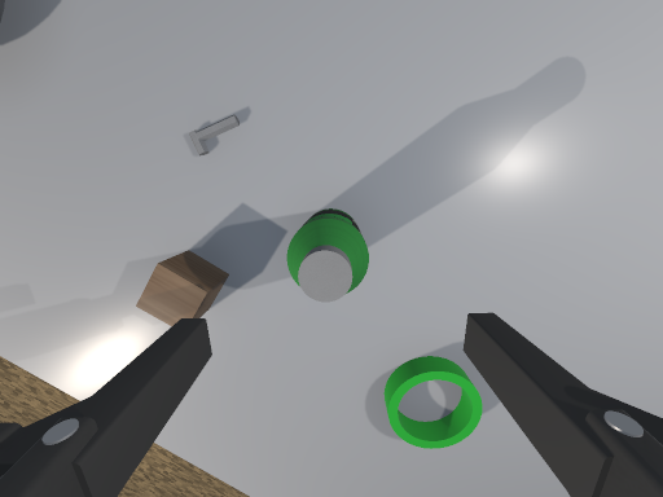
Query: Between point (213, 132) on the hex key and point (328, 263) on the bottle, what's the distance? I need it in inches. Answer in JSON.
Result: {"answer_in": 6.8}
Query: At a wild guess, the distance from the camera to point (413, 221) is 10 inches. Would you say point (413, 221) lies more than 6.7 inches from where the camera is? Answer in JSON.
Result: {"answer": true}
